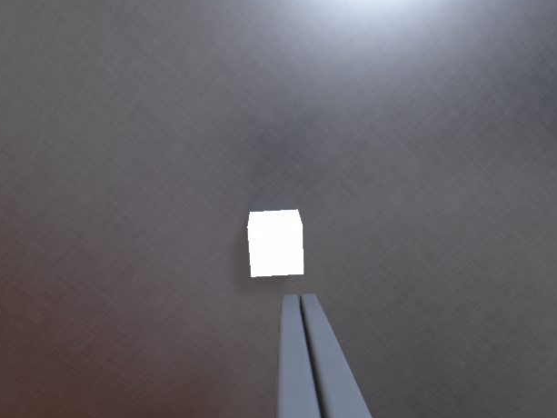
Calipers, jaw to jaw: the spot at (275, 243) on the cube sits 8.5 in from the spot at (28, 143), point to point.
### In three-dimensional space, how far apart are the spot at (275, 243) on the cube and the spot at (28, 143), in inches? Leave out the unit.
8.5

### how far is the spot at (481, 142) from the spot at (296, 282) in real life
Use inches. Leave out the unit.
7.8

